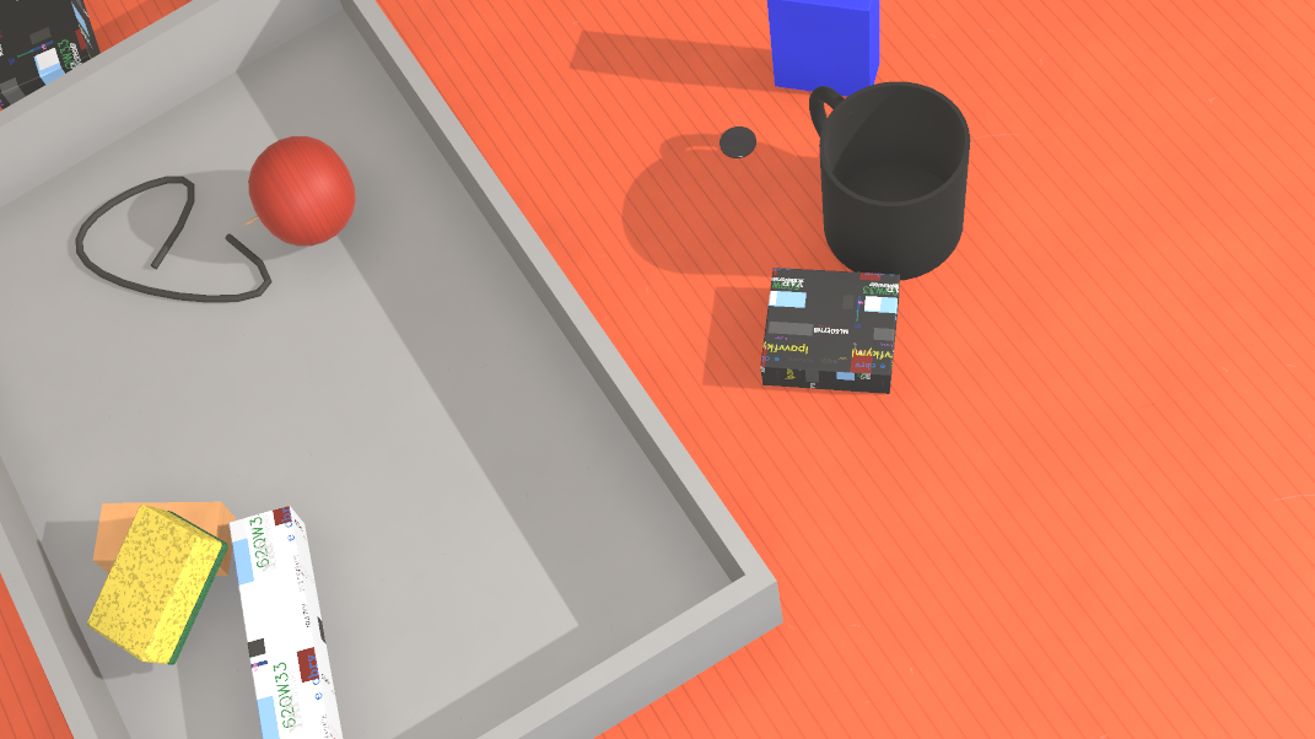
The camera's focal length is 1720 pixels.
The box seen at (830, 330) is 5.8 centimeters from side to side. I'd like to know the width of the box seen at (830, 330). 5.8 centimeters
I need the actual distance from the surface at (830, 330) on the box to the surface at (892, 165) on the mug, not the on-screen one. 10.5 centimeters
